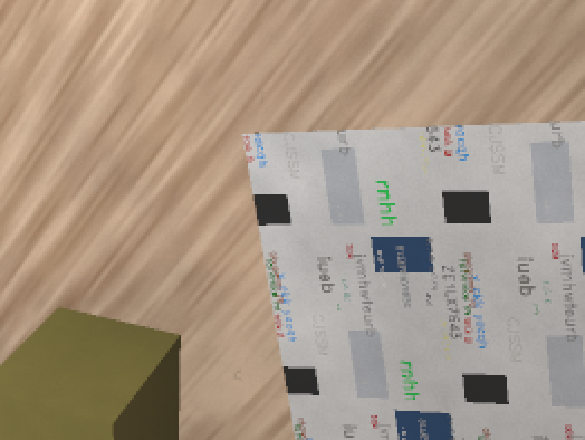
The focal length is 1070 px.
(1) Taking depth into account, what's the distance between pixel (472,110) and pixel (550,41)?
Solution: 37 mm
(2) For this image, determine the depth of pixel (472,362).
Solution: 413 mm
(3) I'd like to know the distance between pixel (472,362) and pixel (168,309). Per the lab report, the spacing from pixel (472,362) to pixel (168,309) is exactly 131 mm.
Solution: 131 mm
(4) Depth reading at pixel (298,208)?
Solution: 424 mm
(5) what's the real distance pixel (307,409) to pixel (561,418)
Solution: 106 mm
